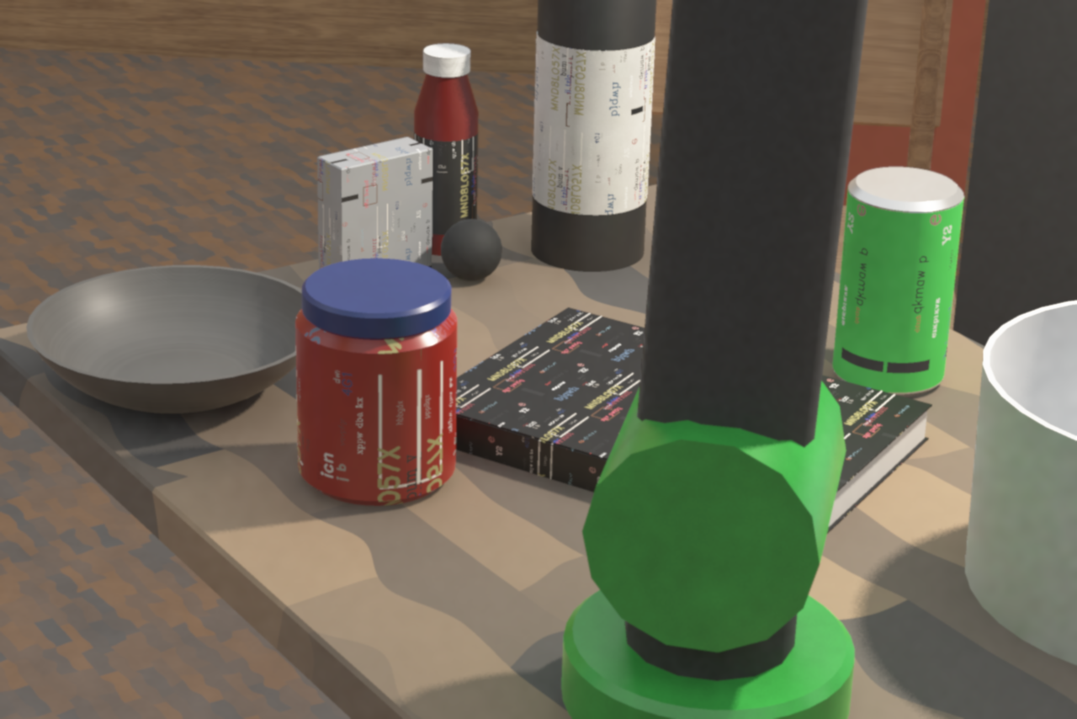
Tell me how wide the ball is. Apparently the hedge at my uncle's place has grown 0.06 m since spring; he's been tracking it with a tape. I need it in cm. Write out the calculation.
Depth: about 149.4 cm
Edges: (441, 250), (501, 250)
Apparent size = 501 - 441 = 60 px
Focal length: about 2340 px
Actual size = depth * apparent size / focal length = 149.4 * 60 / 2340 = 3.8 cm
